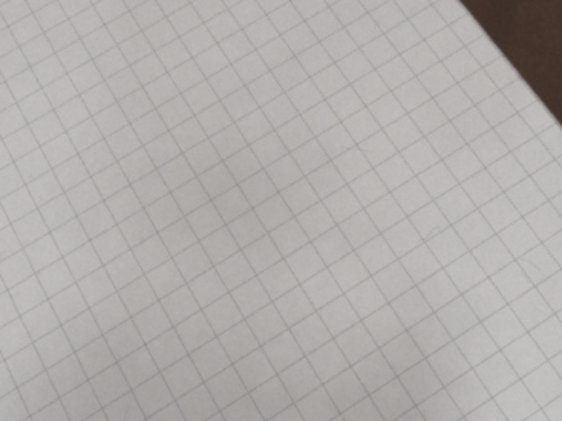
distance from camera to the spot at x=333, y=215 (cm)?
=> 23.7cm from the camera.
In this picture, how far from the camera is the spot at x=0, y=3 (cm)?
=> Roughly 29cm from the viewpoint.
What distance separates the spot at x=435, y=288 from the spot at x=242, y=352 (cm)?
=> I get 6.7cm.
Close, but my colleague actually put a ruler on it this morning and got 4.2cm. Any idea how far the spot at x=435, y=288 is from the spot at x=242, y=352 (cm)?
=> No need to estimate: it's 4.2cm.
